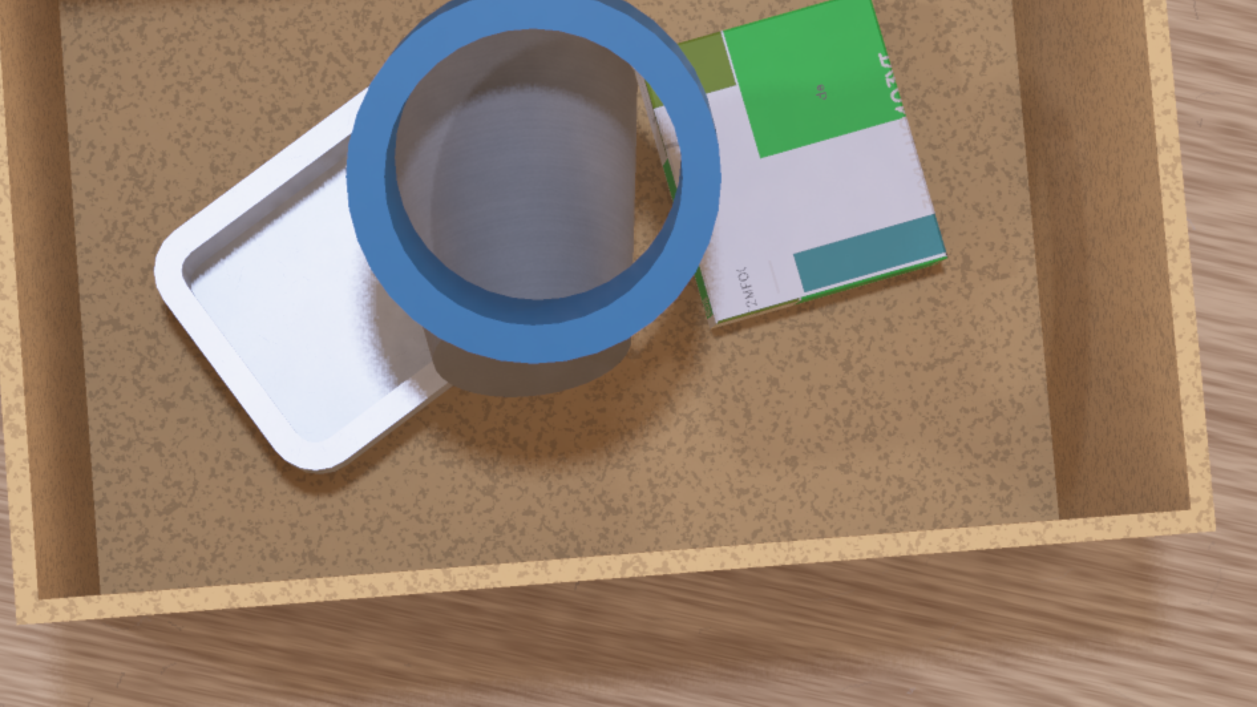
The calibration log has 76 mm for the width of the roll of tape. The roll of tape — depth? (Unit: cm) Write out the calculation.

Real size: about 7.6 cm (as stated)
Edge pixels: (401, 306), (670, 37)
Size in the image = sqrt((670 - 401)^2 + (306 - 37)^2) = 380 px
Focal length: about 4270 px
Distance = focal length * real size / size in the image = 4270 * 7.6 / 380 = 85.4 cm
